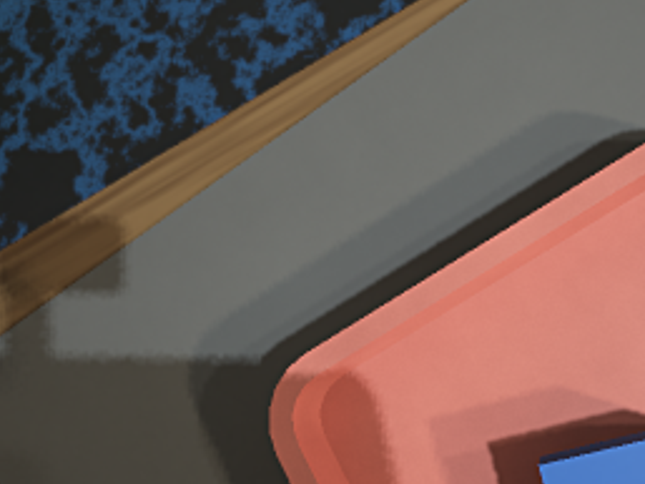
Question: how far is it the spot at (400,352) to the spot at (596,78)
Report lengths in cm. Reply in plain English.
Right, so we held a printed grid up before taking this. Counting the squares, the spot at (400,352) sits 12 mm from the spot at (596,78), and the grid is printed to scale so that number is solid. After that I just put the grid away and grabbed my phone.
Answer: I think there's been a mix-up: it looks like 11.9 centimeters, not 12 mm.

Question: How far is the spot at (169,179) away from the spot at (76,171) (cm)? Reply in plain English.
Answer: Close to 107.9 centimeters.

